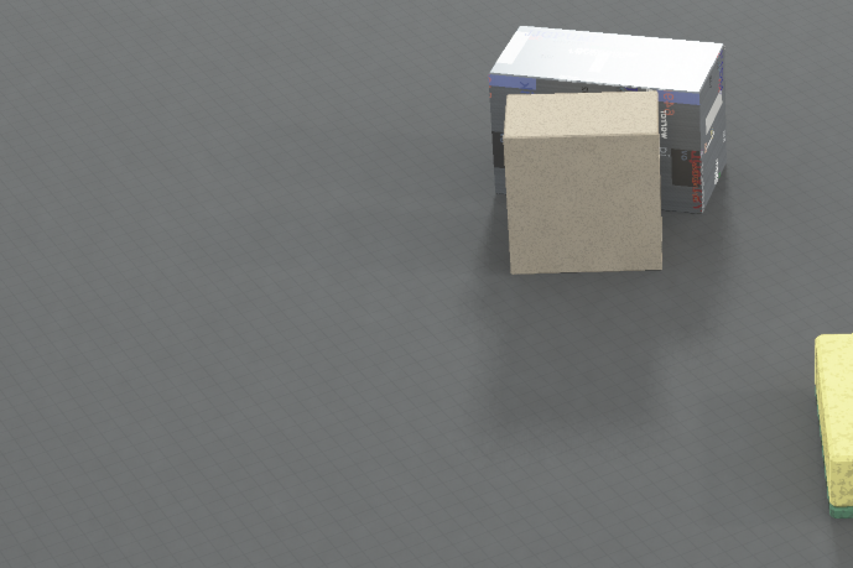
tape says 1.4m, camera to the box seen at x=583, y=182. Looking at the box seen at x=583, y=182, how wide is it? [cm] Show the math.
Depth = 140.0 cm (your figure)
Opposite edges: (506, 184), (658, 180)
Size in the image = sqrt((658 - 506)**2 + (184 - 180)**2) = 152 px
Focal length ~ 2950 px
True size = depth * size in the image / focal length = 140.0 * 152 / 2950 = 7.2 cm
